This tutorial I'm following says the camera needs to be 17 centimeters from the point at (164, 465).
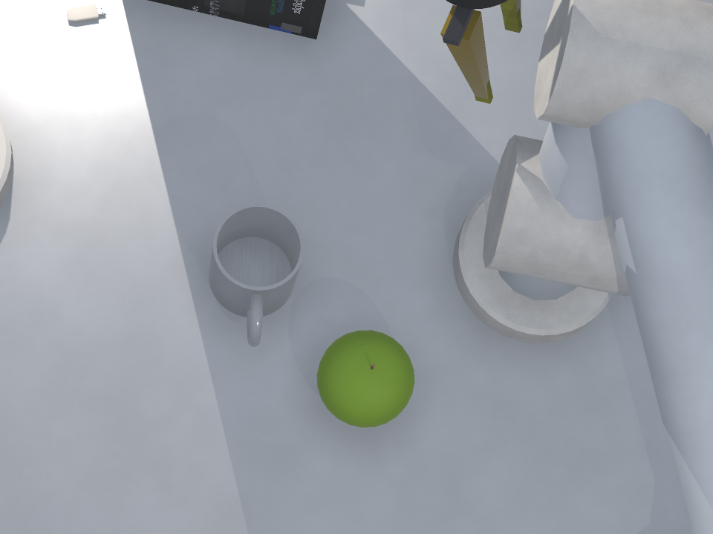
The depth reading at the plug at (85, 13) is 144 centimeters.
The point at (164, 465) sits 133.8 centimeters from the camera.
